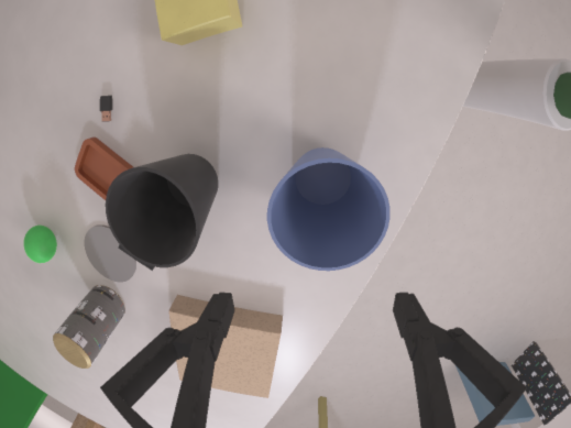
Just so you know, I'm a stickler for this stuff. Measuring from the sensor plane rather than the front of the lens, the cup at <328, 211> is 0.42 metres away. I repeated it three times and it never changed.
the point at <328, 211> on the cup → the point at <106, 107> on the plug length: 0.375 metres.
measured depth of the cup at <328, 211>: 0.42 metres.
